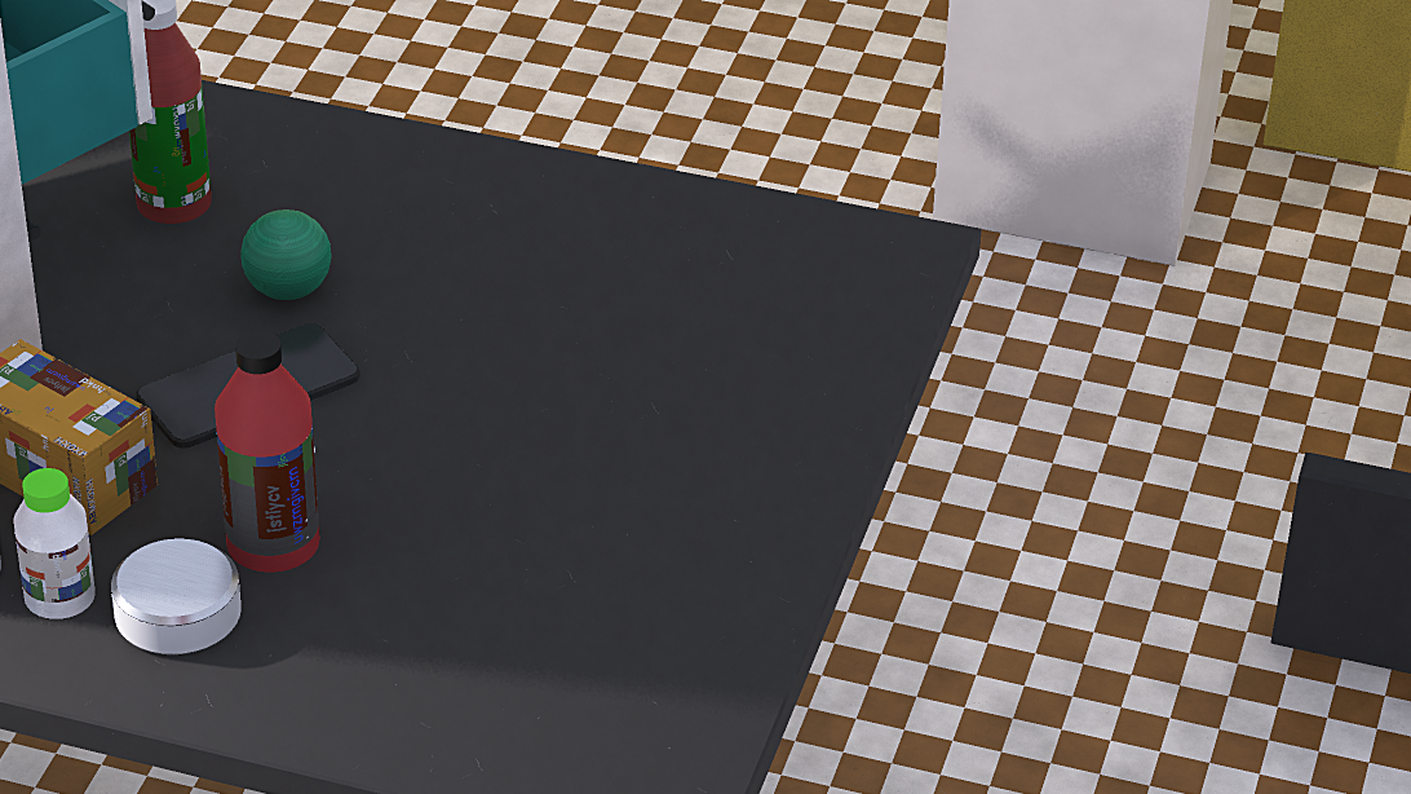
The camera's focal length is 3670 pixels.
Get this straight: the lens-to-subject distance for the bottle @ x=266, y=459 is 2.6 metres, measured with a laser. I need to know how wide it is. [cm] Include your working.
Depth ≈ 260.0 cm, as given
Edges: (219, 454), (313, 447)
Apparent size = sqrt((313 - 219)^2 + (454 - 447)^2) = 94 px
Physical size = depth * apparent size / focal length = 260.0 * 94 / 3670 = 6.7 cm
